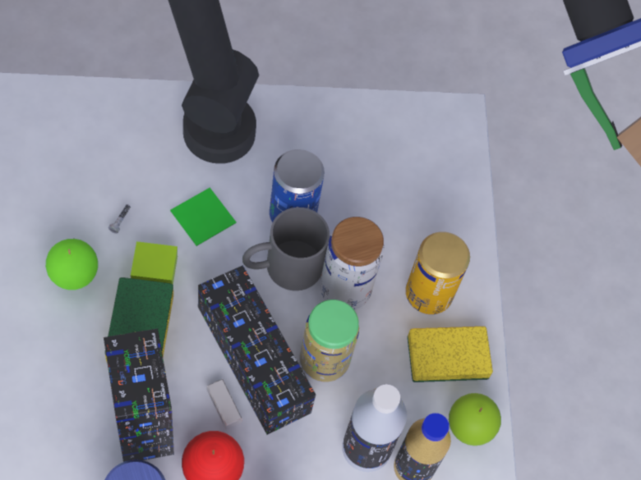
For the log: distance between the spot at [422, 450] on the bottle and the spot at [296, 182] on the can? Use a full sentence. The straight-line distance between the spot at [422, 450] on the bottle and the spot at [296, 182] on the can is 0.39 meters.
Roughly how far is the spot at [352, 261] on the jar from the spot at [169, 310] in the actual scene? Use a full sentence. The straight-line distance between the spot at [352, 261] on the jar and the spot at [169, 310] is 0.26 meters.
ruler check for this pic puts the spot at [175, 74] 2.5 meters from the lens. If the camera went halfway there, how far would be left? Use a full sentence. It works out to 1.25 meters.
